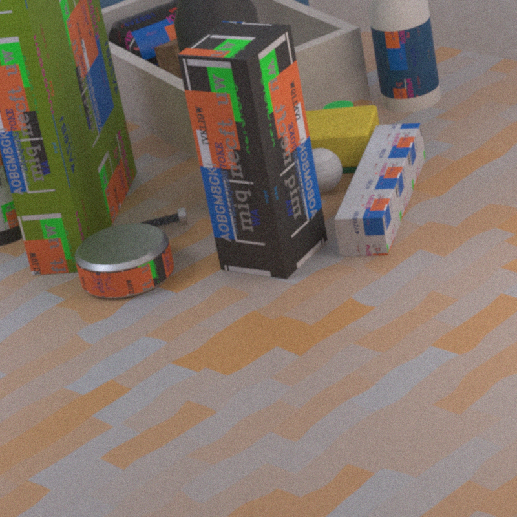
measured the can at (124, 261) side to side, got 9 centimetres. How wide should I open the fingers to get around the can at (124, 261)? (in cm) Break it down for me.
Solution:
Actual span = 9.0 cm (your figure)
So the width is 9.0 cm.
